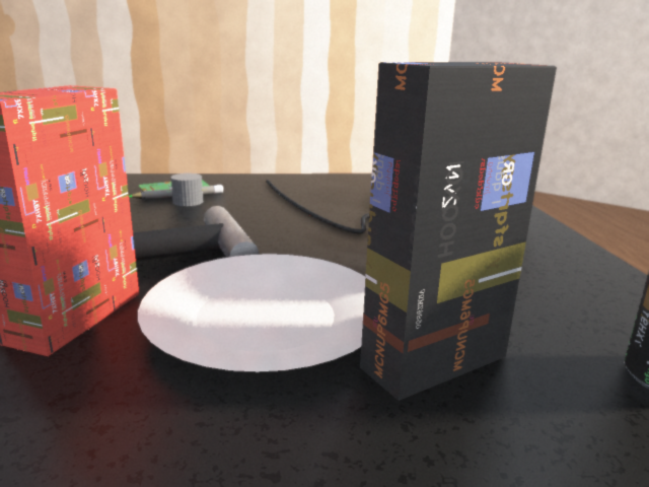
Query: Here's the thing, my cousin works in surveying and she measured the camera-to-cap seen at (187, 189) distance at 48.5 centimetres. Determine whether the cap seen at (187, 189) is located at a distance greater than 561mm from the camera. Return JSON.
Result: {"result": false}
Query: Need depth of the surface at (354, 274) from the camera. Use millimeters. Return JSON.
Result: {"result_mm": 332}
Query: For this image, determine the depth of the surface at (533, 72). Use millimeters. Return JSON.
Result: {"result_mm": 213}
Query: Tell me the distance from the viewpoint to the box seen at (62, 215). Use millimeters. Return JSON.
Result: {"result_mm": 255}
